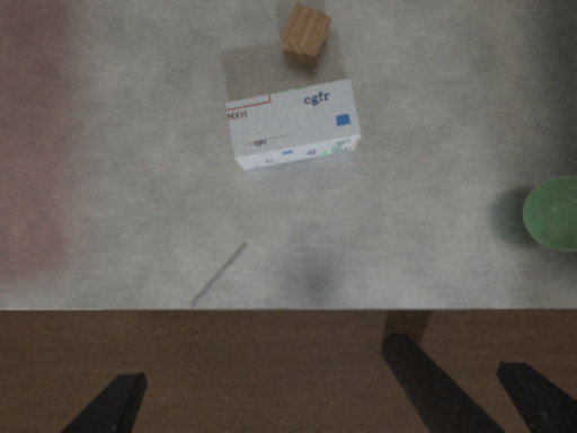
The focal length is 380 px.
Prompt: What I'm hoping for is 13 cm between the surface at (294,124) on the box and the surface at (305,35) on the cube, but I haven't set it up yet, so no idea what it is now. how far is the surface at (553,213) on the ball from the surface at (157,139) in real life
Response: About 37.3 cm

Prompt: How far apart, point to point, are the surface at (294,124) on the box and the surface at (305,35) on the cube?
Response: About 9.3 cm

